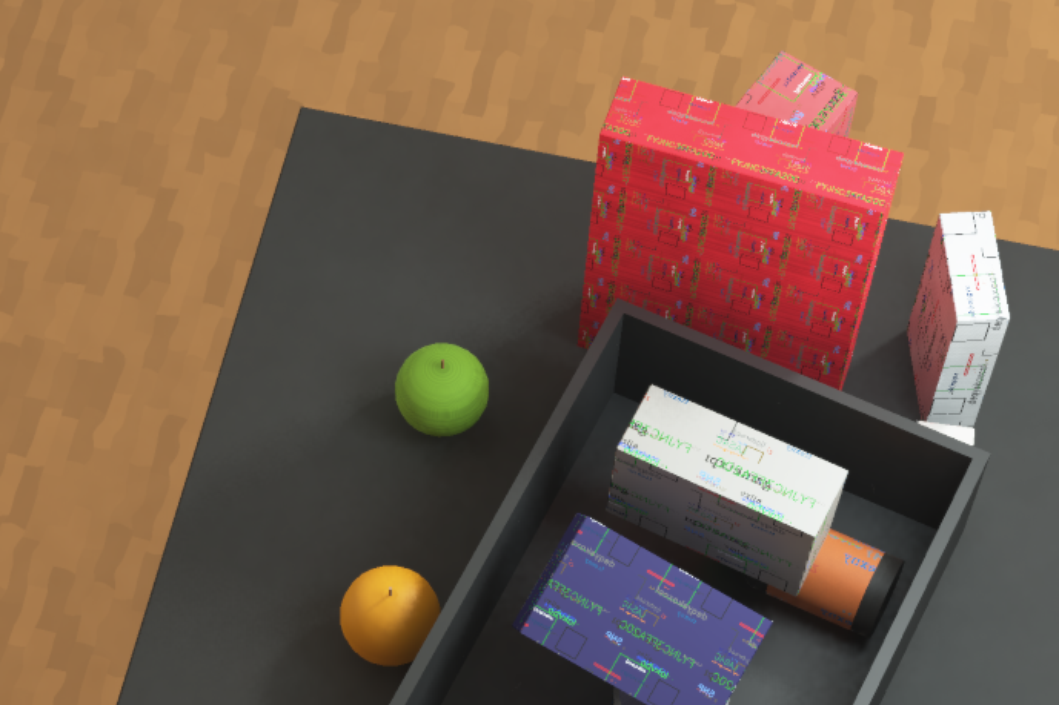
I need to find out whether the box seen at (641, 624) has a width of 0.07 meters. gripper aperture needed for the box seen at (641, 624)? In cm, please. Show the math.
Distance: about 218.8 cm
Edges: (609, 681), (674, 566)
Size in the image = sqrt((674 - 609)^2 + (681 - 566)^2) = 132 px
Focal length: about 3080 px
Real size = distance * size in the image / focal length = 218.8 * 132 / 3080 = 9.4 cm
